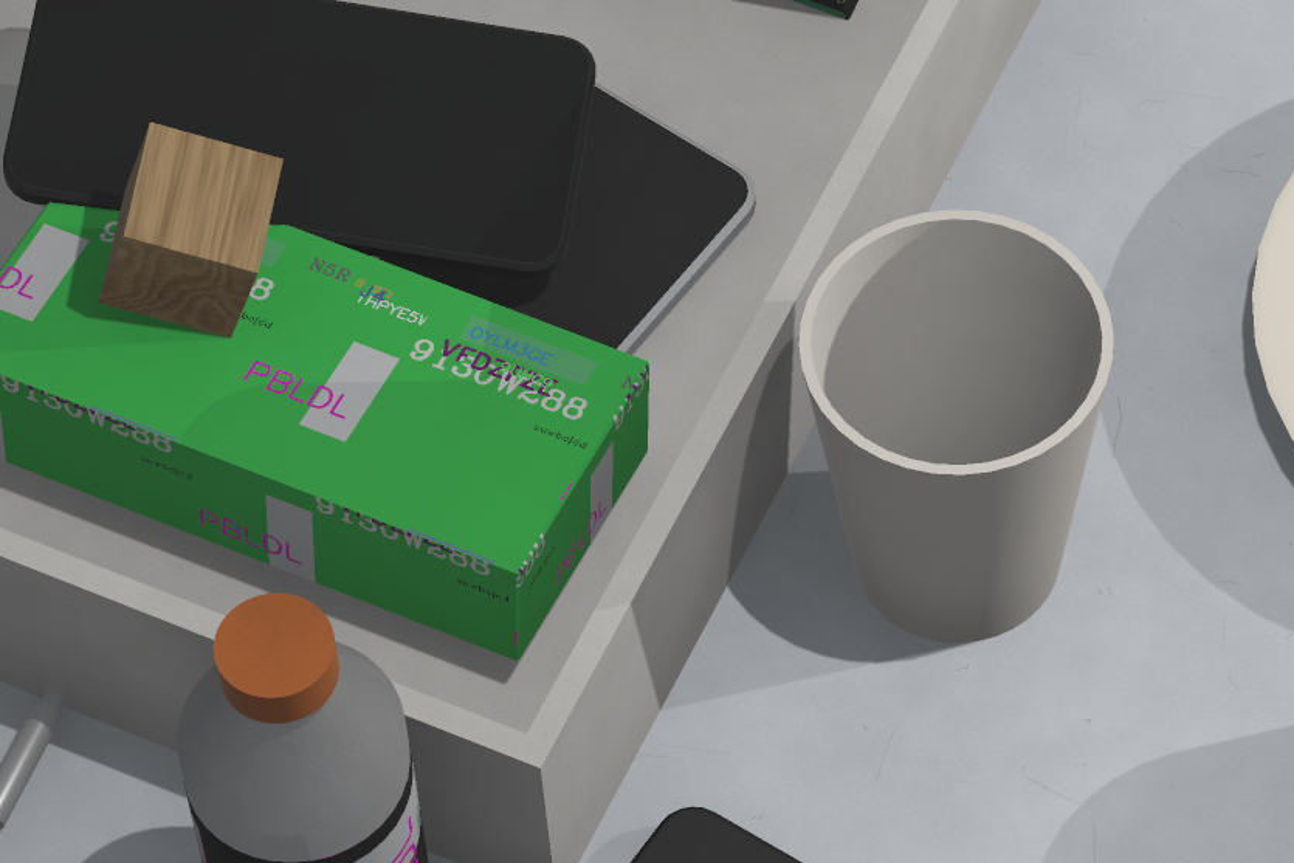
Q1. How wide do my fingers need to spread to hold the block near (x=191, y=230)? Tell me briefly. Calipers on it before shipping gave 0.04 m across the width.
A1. 0.04 m, going by the figure you gave.

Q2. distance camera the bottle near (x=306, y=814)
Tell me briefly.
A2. That's 1.59 m.

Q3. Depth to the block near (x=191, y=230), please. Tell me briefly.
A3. The camera is 1.7 m from the block near (x=191, y=230).

